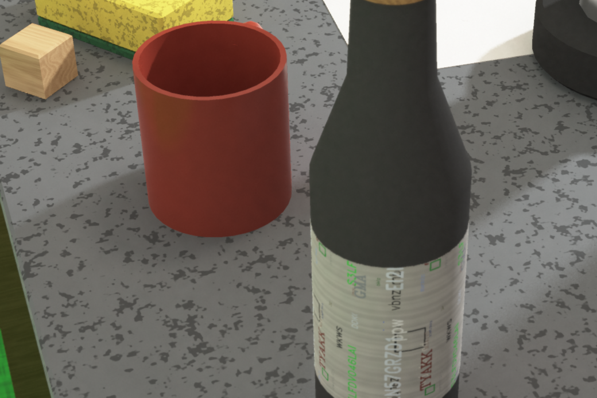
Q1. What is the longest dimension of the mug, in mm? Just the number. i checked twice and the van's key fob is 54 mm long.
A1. 112

